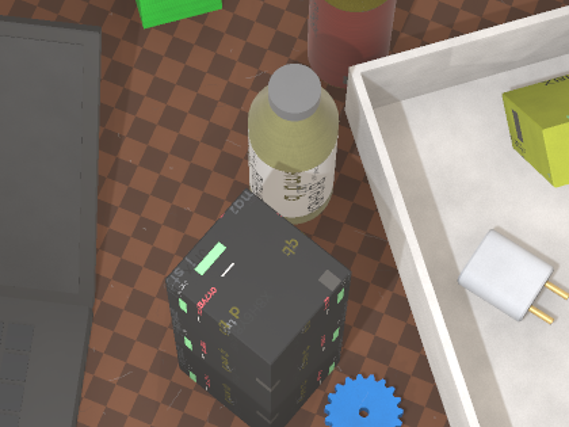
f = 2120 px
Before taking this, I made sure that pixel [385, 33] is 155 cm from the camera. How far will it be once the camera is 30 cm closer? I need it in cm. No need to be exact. Going by the figure you gave, it's 125 cm.
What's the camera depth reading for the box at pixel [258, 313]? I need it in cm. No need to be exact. 133 cm.
